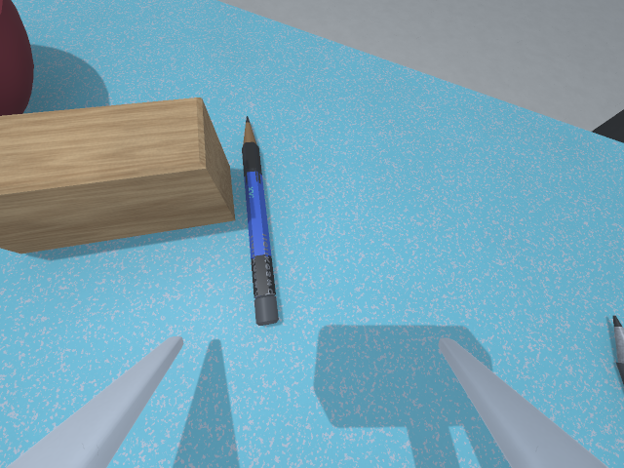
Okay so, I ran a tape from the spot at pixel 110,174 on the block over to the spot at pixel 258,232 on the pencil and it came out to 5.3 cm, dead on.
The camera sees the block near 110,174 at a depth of 7.5 cm.
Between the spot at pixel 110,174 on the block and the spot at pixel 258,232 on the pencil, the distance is 5.3 cm.
